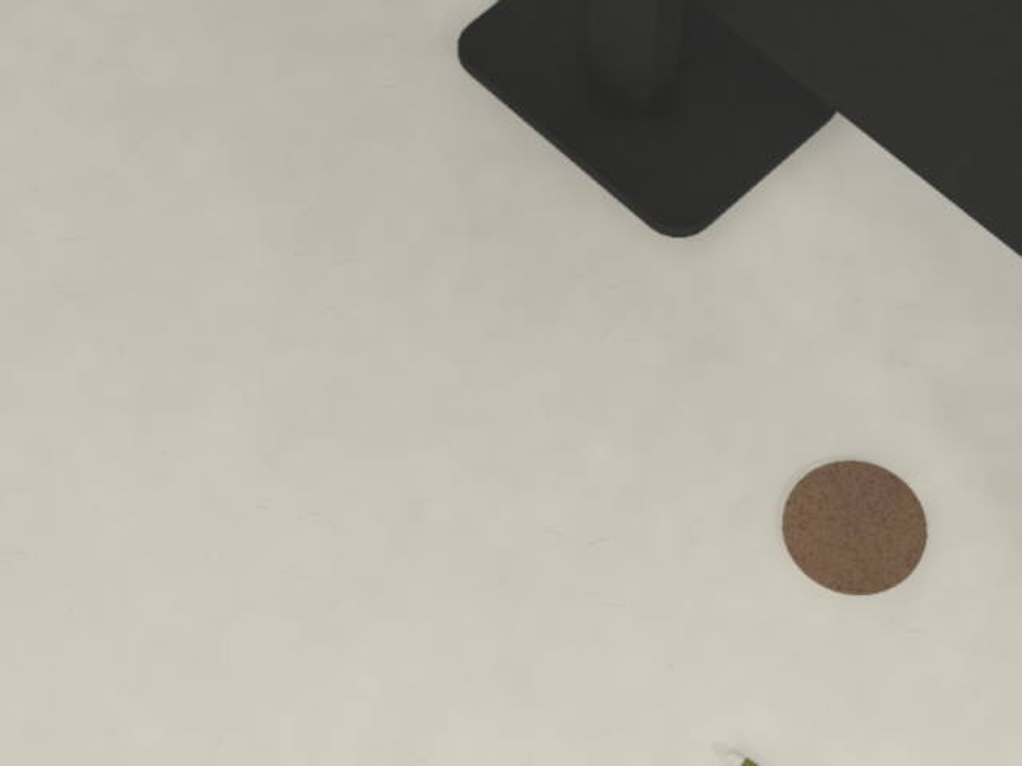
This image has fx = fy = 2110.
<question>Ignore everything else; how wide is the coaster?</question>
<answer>0.09 metres</answer>
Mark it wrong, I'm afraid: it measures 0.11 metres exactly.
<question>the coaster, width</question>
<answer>0.11 metres</answer>
